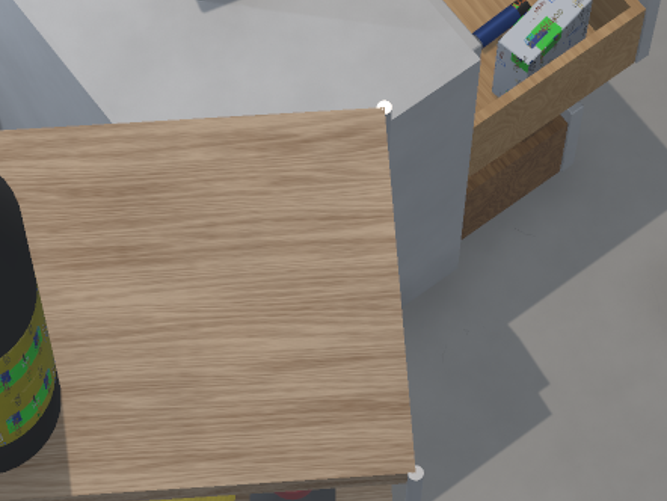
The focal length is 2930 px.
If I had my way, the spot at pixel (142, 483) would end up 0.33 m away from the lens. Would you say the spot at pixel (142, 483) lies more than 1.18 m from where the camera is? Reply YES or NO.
YES.
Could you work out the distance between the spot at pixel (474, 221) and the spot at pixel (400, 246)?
0.13 m.
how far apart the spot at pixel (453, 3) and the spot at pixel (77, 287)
0.67 m.
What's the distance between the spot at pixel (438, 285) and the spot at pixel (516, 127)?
0.18 m.
